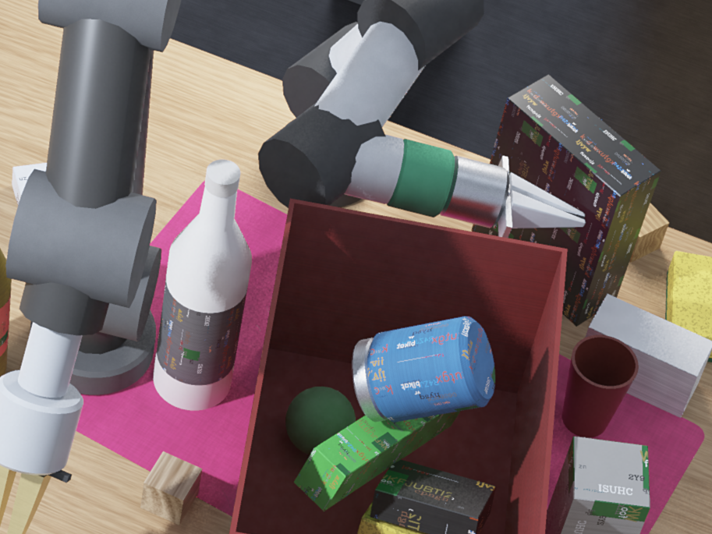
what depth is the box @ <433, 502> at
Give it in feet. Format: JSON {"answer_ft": 7.2}
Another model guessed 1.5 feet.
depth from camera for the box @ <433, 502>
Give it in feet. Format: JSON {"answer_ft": 7.2}
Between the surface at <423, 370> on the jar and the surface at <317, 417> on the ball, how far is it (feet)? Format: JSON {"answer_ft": 0.7}
